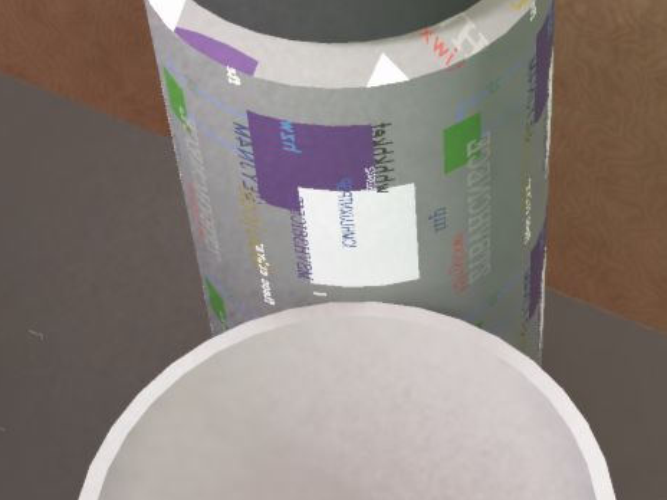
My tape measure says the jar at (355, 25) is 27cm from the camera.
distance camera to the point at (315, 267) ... 31.5cm
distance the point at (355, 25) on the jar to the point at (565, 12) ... 61.7cm
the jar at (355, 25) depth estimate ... 27cm
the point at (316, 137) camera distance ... 28.7cm
